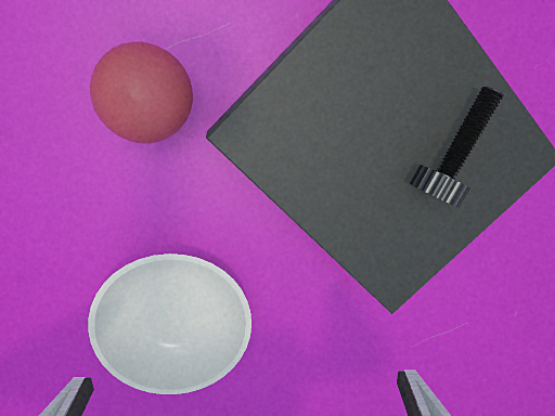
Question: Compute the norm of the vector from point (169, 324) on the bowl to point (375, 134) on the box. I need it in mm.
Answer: 151 mm

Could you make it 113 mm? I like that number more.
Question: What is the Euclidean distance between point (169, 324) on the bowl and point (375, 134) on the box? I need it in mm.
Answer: 151 mm

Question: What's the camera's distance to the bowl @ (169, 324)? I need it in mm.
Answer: 237 mm

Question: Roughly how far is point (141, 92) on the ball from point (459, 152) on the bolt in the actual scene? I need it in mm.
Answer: 136 mm

